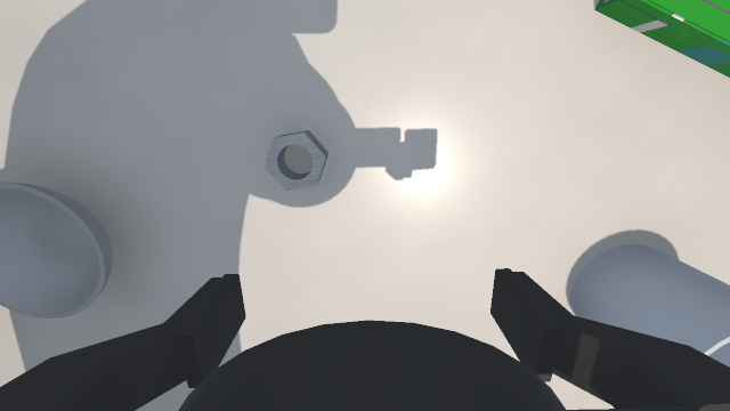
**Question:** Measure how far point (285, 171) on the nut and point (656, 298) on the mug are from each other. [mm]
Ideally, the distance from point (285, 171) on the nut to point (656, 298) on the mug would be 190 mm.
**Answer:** 227 mm.

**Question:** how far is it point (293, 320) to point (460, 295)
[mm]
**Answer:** 128 mm.

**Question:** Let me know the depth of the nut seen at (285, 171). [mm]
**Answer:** 192 mm.

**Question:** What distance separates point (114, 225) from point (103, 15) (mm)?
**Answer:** 129 mm.

